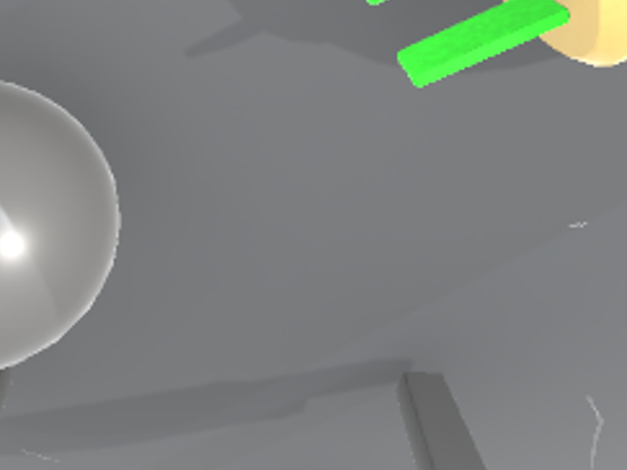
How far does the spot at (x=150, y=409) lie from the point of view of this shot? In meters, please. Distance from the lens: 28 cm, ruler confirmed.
0.28m
